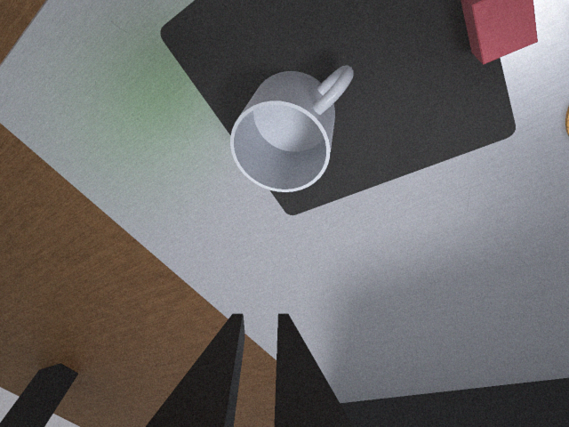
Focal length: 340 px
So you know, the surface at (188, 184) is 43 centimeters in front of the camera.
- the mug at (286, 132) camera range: 35.7 centimeters.
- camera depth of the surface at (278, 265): 49.7 centimeters.
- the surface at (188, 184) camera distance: 43 centimeters.
